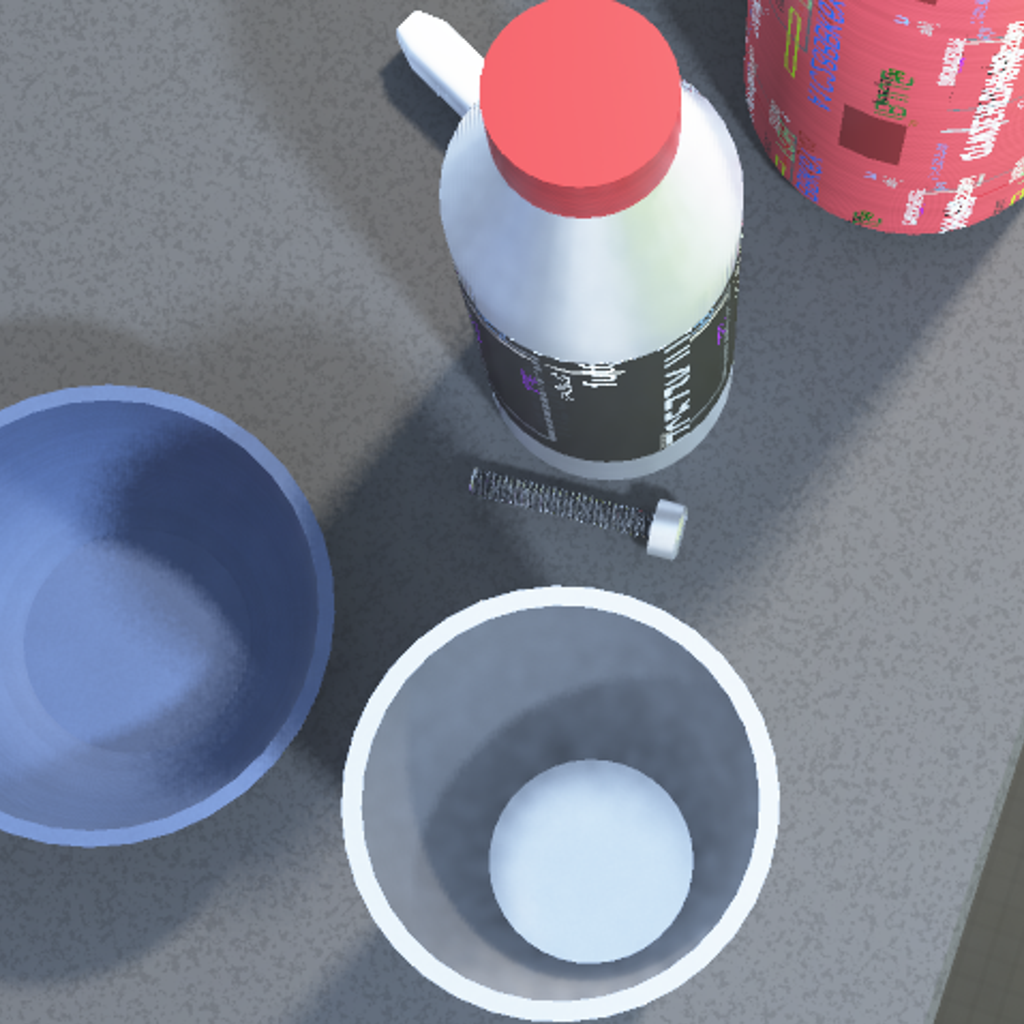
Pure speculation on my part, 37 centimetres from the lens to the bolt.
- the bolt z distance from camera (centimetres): 47
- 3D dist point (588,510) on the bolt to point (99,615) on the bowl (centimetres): 10
